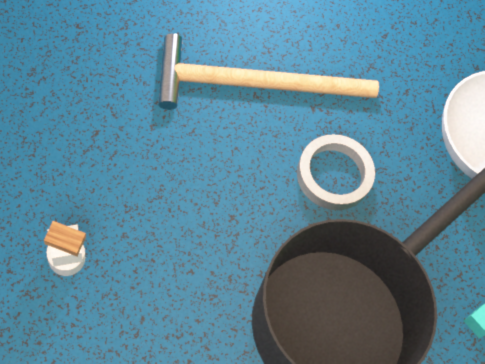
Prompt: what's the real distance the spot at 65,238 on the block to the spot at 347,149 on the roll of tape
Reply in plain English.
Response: approx 0.41 metres

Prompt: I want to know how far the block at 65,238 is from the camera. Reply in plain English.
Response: 1.02 metres from the camera.

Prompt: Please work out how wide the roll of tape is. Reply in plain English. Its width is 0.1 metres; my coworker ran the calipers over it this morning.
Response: You said it's 0.1 metres.

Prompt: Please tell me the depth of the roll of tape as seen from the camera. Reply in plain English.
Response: The depth is 1.162 metres.

